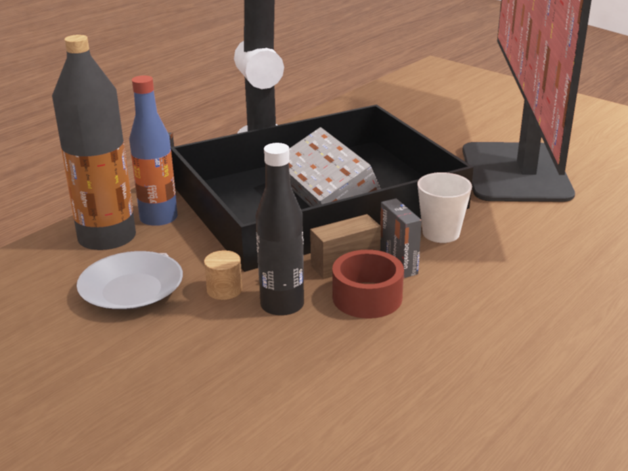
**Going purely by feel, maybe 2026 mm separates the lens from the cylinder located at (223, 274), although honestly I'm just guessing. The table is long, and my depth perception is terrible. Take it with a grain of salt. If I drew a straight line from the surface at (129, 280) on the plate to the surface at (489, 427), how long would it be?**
Approximately 547 mm.

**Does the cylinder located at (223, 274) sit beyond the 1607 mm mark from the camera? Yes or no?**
no

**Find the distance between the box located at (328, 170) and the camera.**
That's 1339 mm.

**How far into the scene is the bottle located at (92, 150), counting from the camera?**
It's roughly 1209 mm from the lens.

